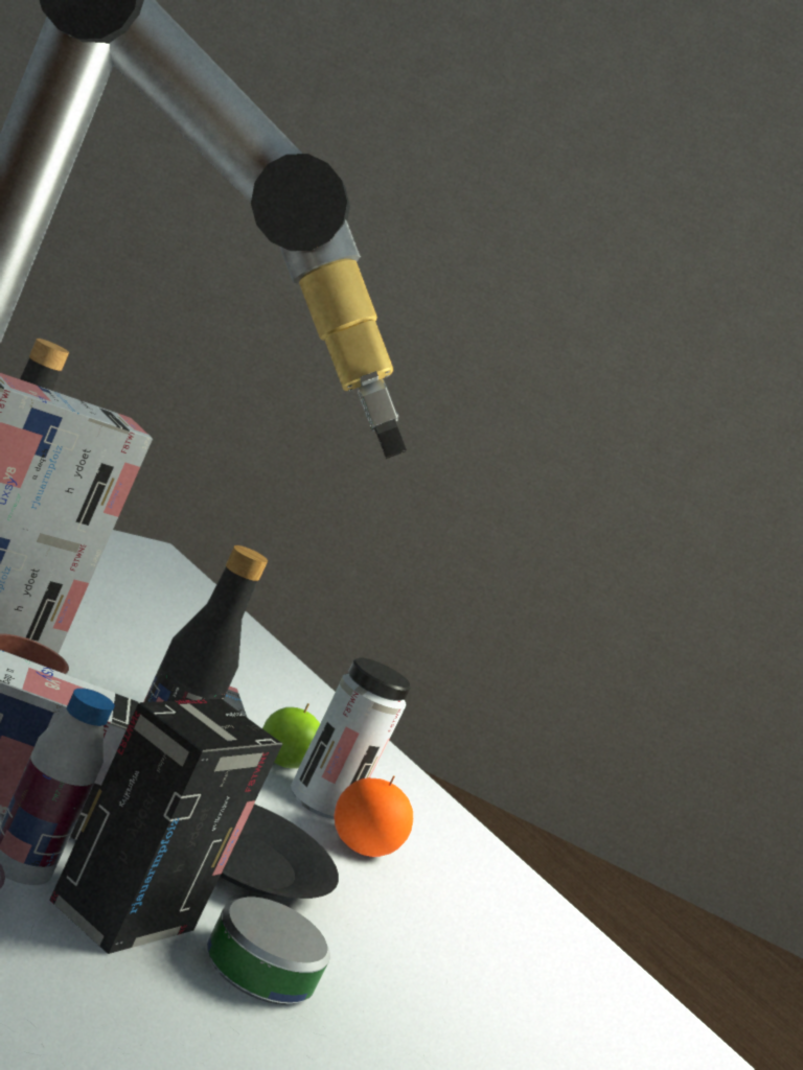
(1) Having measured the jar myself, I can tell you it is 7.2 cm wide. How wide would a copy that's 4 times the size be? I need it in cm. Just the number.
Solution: 28.8
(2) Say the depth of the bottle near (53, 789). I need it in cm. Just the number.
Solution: 107
